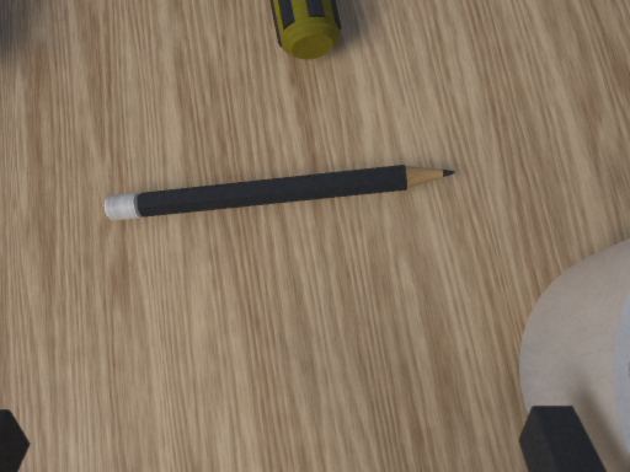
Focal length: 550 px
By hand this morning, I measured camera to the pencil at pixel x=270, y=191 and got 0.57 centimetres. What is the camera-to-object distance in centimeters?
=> 0.57 centimetres can't be right. It looks like about 19.4 centimetres.
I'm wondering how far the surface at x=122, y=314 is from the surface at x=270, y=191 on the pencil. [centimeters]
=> 7.1 centimetres
